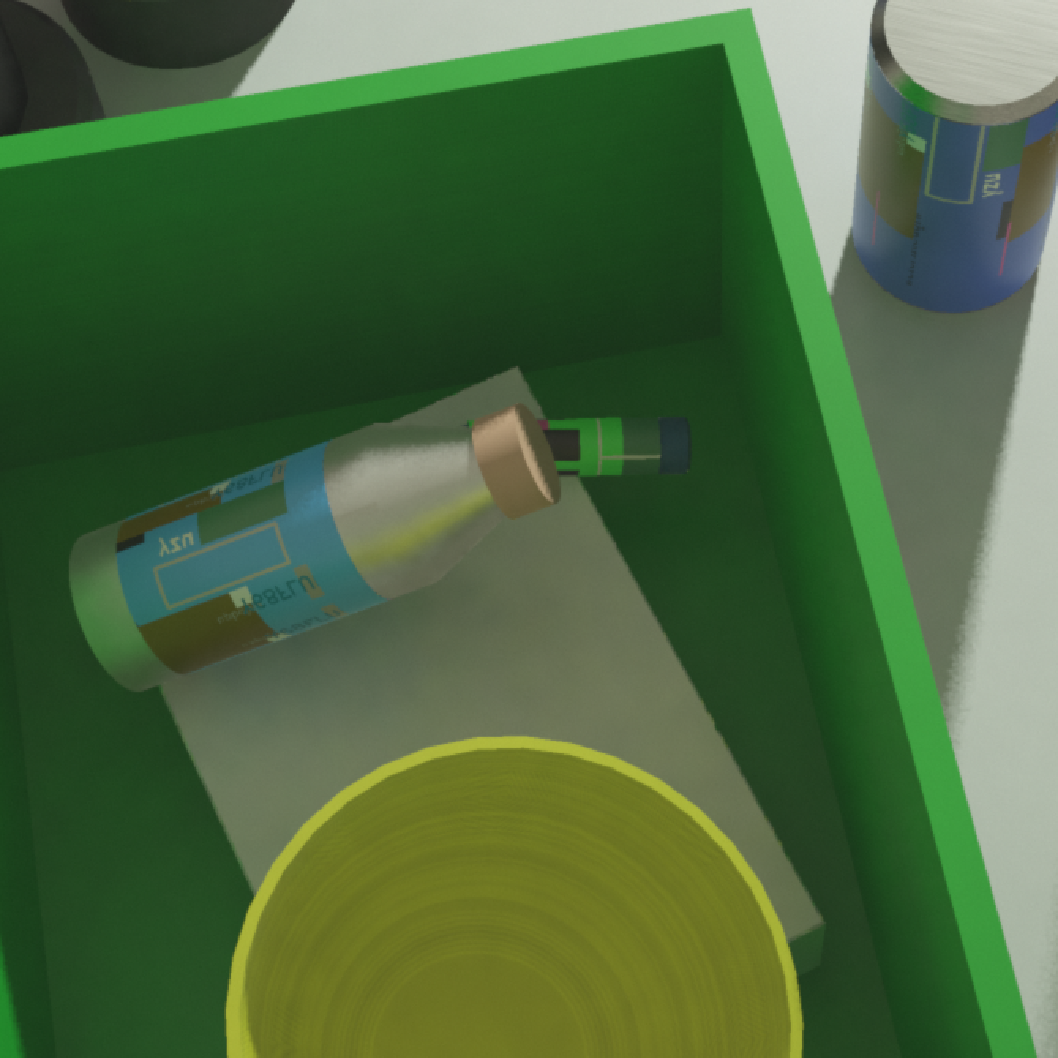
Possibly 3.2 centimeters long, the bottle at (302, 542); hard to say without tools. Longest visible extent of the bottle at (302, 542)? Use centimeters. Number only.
13.9

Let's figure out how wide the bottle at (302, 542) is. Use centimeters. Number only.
4.6

